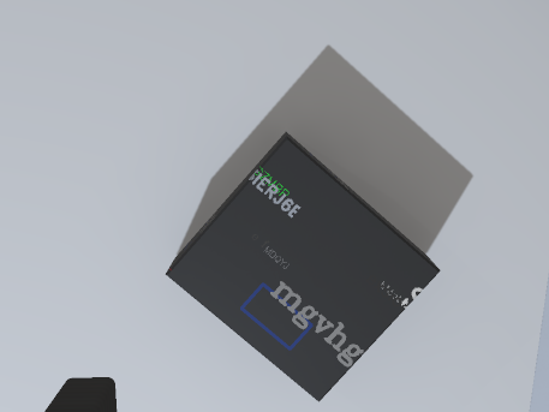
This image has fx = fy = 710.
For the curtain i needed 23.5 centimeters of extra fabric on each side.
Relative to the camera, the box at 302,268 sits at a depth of 23.8 centimeters.
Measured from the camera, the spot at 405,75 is 25.1 centimeters away.
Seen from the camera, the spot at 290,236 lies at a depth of 23.6 centimeters.
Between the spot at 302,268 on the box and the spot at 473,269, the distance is 6.9 centimeters.
